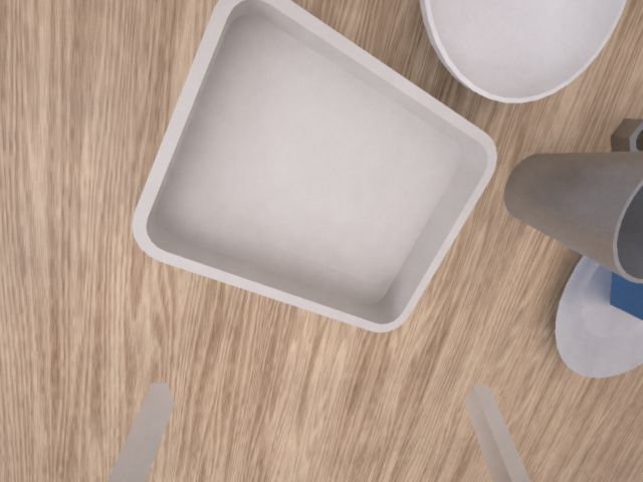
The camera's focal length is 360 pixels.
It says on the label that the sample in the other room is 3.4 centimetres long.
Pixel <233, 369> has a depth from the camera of 30 centimetres.
